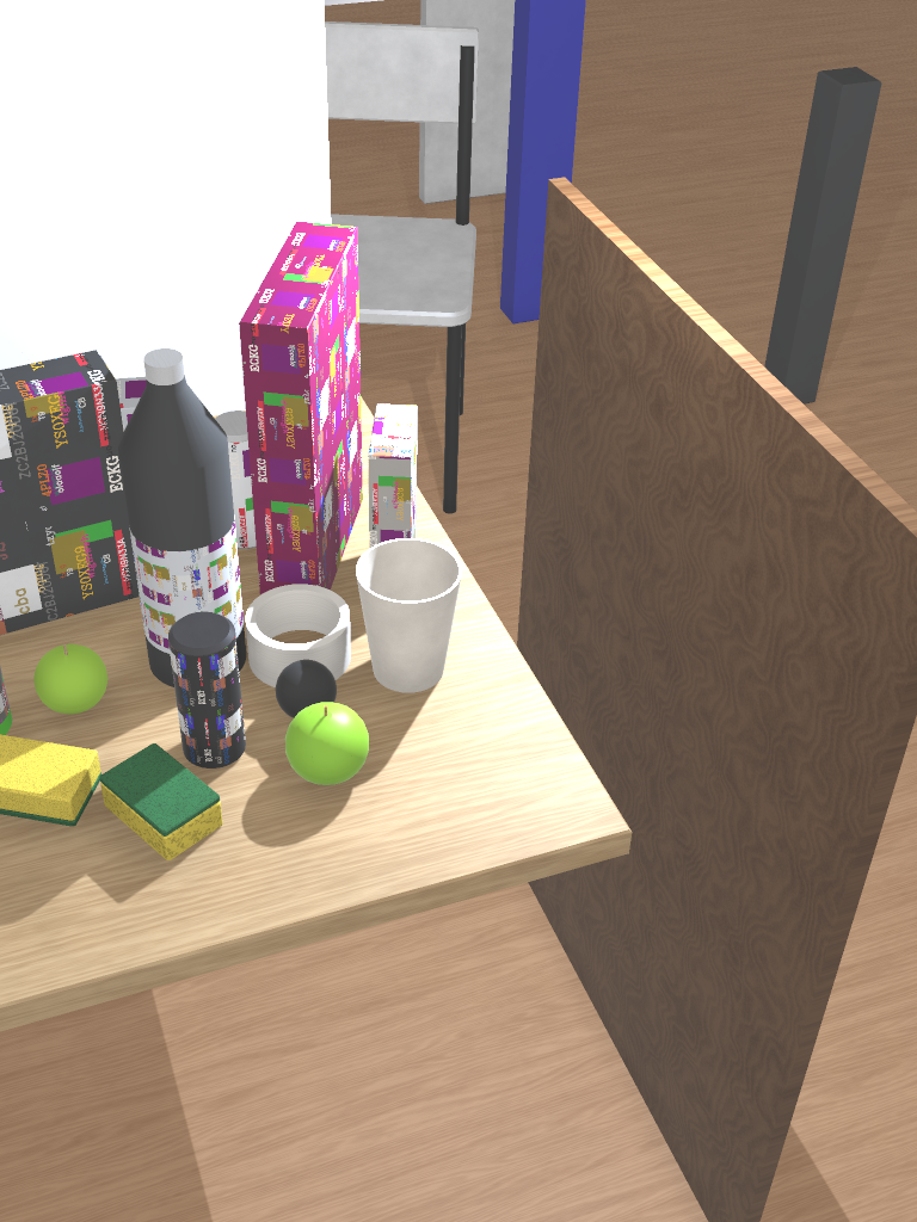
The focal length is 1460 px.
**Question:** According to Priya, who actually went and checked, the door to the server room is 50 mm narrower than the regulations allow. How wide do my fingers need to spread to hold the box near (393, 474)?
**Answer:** Roughly 43 mm

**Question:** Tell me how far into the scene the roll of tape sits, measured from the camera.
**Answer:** Roughly 1360 mm

